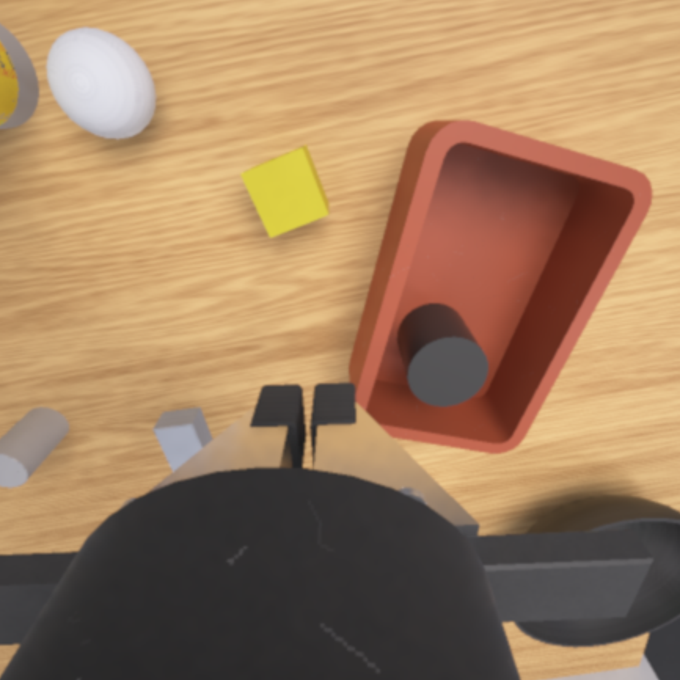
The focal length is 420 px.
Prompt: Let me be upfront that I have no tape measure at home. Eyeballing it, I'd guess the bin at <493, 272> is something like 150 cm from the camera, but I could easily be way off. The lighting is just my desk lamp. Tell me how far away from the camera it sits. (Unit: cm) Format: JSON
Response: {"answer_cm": 24.7}

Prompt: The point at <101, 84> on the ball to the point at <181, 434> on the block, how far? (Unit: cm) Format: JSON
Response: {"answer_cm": 19}

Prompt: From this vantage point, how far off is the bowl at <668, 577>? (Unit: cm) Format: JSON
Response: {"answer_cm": 33.7}

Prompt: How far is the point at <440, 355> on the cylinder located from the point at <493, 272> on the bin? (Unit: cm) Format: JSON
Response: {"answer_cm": 6.7}

